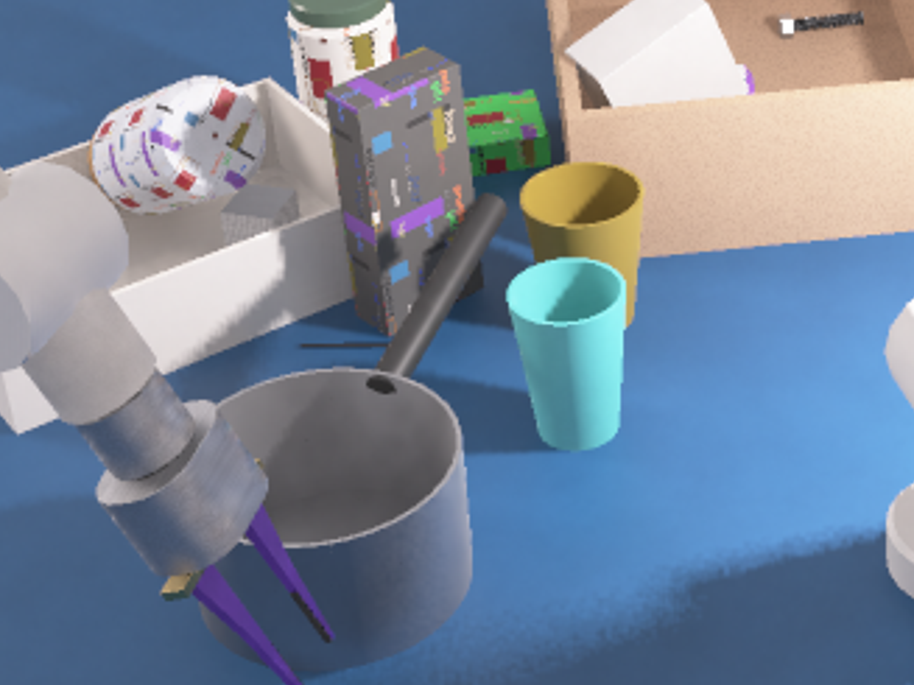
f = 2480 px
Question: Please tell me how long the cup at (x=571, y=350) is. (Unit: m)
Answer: 0.12

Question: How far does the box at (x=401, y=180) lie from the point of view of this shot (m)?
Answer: 1.67

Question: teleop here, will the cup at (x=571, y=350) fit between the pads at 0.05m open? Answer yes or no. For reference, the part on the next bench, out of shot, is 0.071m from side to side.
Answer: no

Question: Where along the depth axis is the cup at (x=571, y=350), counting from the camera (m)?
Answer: 1.55

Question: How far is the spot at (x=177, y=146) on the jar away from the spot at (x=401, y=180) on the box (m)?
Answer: 0.16

